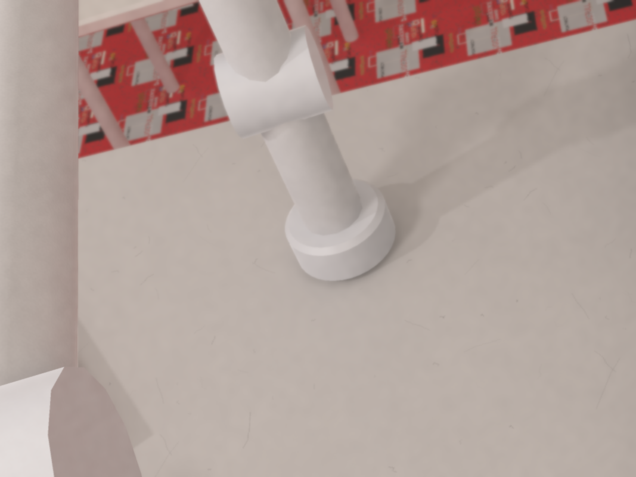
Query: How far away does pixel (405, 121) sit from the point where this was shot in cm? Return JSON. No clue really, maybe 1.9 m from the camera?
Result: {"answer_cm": 105.4}
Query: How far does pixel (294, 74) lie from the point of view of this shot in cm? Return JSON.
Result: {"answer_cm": 84.4}
